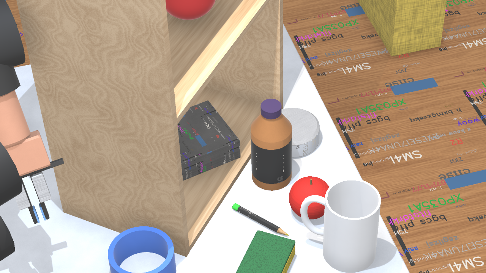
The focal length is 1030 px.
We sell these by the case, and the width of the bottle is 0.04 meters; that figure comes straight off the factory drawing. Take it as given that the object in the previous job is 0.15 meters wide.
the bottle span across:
0.04 meters.
